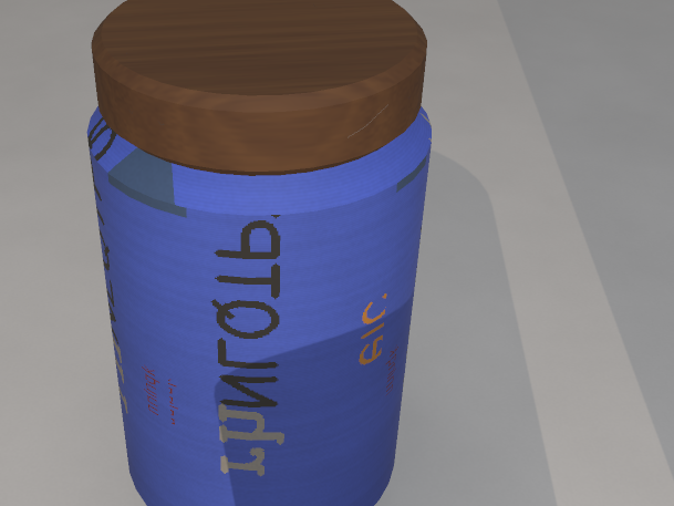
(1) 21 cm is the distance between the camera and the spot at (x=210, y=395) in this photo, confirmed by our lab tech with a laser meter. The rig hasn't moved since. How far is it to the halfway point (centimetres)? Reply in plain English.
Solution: Going by the figure you gave, it's 10.5 cm.
